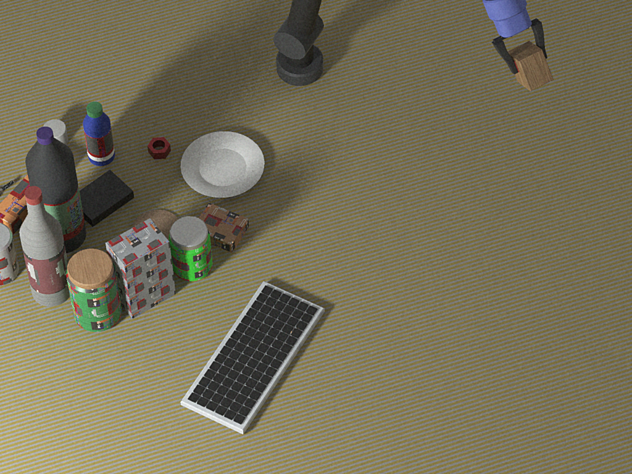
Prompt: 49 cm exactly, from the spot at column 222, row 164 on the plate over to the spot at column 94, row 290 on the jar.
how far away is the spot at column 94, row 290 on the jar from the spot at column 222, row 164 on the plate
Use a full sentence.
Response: As the crow flies, the spot at column 222, row 164 on the plate to the spot at column 94, row 290 on the jar is 49 cm.

